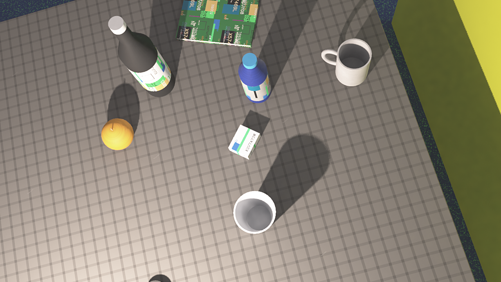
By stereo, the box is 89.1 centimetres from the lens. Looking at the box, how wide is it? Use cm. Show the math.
Depth = 89.1 cm, as given
Endpoints: (234, 136), (255, 147)
Span in the image = √((255 − 234)² + (147 − 136)²) = 24 px
Focal length ≈ 530 px
Real span = depth × span in the image / focal length = 89.1 × 24 / 530 = 4.0 cm
